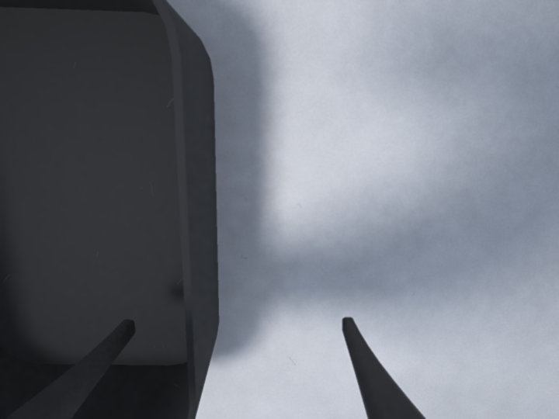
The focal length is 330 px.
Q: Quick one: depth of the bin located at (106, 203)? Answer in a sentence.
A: The depth of the bin located at (106, 203) is 145mm.
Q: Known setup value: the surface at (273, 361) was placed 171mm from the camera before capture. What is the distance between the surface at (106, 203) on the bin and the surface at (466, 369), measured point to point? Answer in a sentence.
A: Between the surface at (106, 203) on the bin and the surface at (466, 369), the distance is 195mm.
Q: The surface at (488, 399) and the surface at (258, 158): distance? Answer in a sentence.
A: The segment joining the surface at (488, 399) and the surface at (258, 158) has a length of 177mm.
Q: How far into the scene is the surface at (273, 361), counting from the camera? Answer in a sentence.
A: Seen from the camera, the surface at (273, 361) lies at a depth of 171mm.
